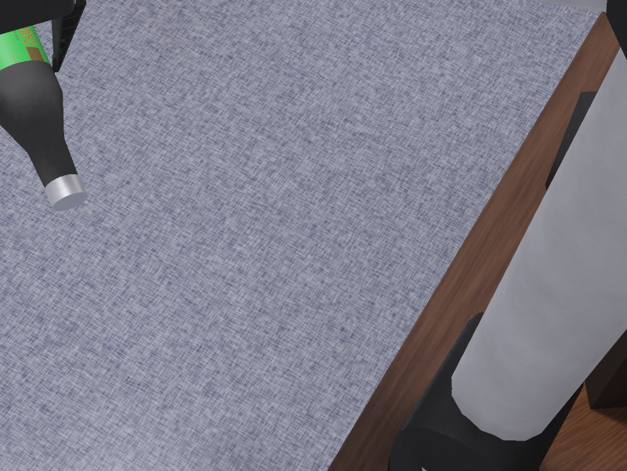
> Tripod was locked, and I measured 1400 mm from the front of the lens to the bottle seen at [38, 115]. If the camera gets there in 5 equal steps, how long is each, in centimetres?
Going by the figure you gave, it's 28 centimeters.
